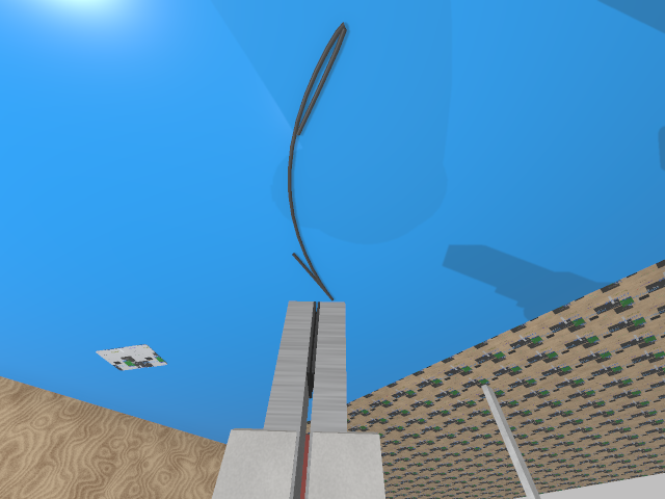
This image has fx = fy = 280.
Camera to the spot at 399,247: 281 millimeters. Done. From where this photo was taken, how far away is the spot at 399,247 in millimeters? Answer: 281
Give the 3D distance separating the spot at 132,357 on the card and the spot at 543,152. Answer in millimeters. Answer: 556
